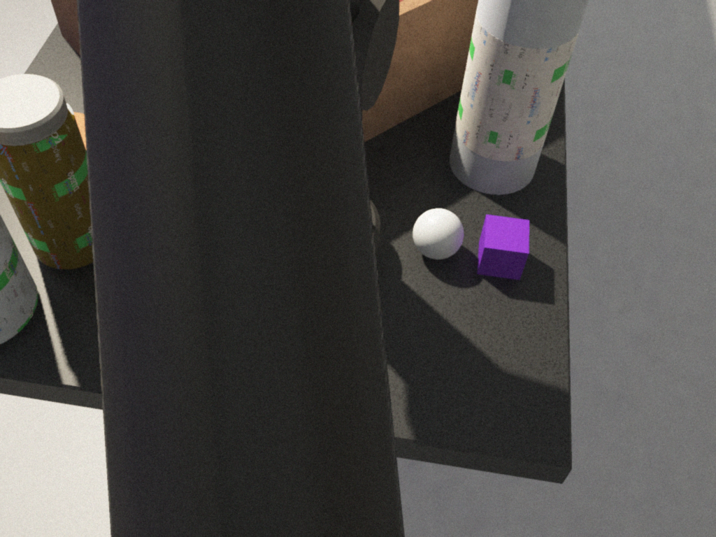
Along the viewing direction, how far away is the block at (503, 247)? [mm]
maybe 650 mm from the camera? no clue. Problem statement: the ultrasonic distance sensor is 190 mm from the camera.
~575 mm
